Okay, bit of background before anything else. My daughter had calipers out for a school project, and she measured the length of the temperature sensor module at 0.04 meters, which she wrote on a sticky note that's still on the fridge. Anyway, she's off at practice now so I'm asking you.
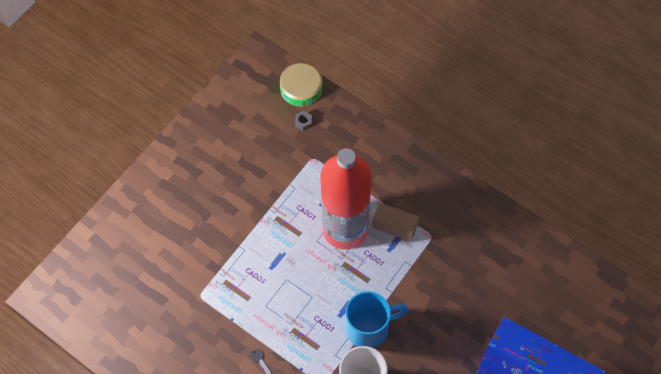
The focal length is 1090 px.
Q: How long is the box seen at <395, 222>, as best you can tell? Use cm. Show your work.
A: Distance ≈ 204.2 cm
Edges: (375, 214), (415, 229)
Apparent size = √((415 − 375)² + (229 − 214)²) = 43 px
Real size = distance × apparent size ÷ focal length = 204.2 × 43 ÷ 1090 = 8.1 cm
